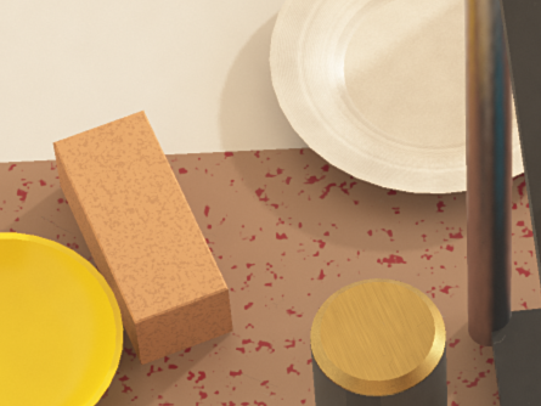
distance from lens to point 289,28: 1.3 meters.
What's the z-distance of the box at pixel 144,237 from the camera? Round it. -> 1.2 meters
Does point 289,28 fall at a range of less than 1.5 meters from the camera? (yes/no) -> yes
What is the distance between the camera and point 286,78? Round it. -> 1.3 meters
